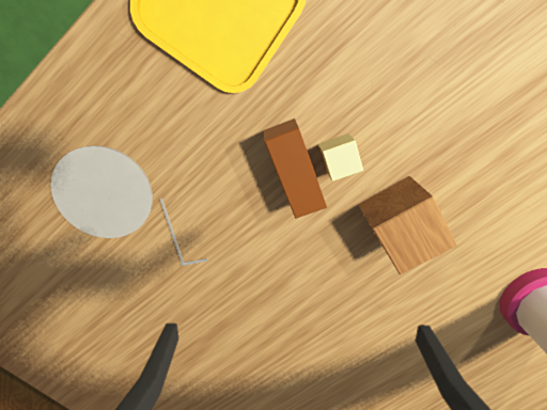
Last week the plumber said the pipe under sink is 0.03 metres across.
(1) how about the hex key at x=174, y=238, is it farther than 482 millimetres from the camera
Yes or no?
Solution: no
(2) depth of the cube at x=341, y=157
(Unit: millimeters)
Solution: 356 millimetres
